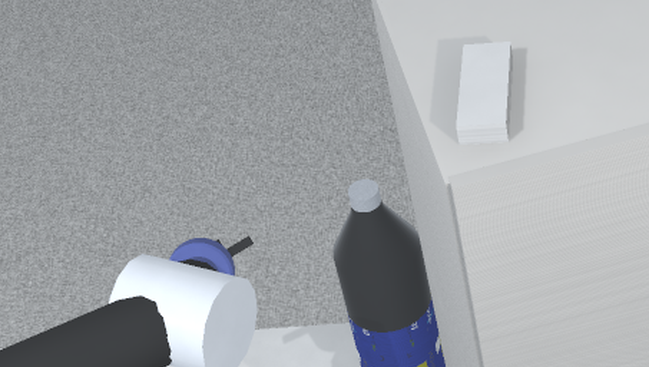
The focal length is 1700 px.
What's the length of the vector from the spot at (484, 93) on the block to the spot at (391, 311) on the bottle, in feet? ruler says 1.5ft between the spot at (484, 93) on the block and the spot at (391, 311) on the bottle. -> 1.5ft
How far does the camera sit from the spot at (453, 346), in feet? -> 4.5ft
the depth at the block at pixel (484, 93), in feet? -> 3.6ft
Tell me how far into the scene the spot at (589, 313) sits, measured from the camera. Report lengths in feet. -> 3.8ft
